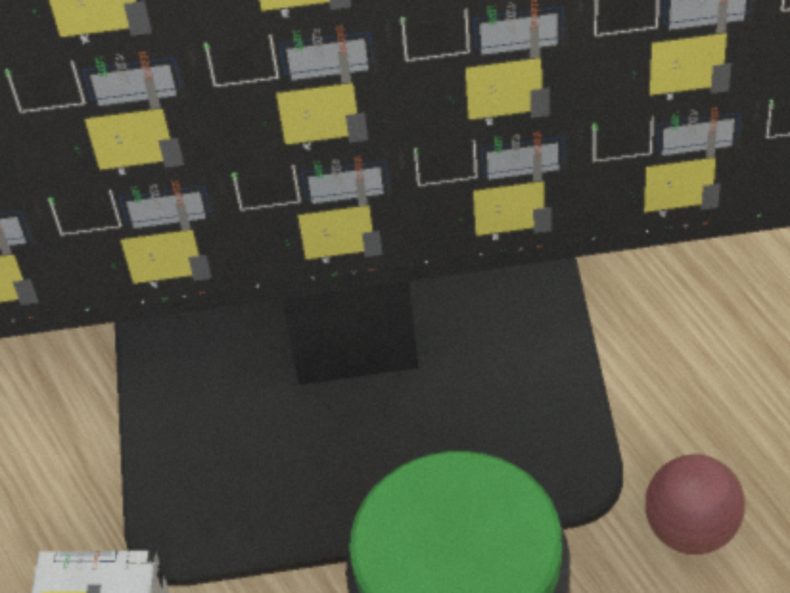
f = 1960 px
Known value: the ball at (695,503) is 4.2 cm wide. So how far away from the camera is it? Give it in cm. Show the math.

True size ≈ 4.2 cm (from the question)
Edges: (645, 504), (744, 504)
Size in the image = 744 - 645 = 99 px
Depth = focal length × true size / size in the image = 1960 × 4.2 / 99 = 83.2 cm
